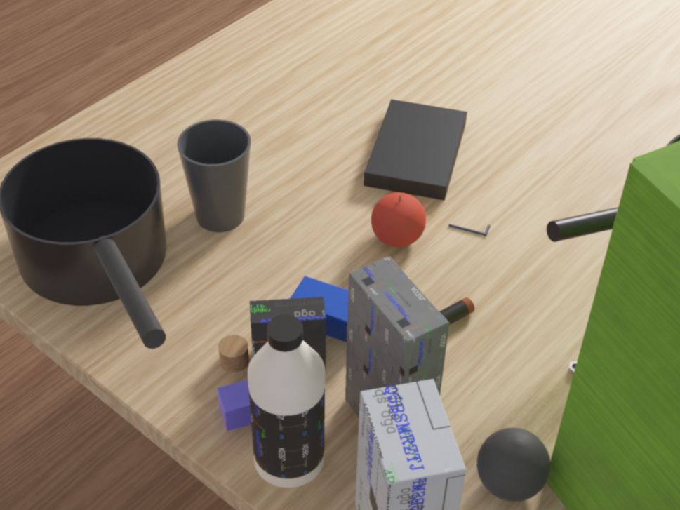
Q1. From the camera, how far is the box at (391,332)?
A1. 91.8 centimetres

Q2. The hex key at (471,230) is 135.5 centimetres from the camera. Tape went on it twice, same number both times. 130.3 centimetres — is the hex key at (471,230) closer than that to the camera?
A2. no

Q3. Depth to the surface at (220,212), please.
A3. 132.1 centimetres

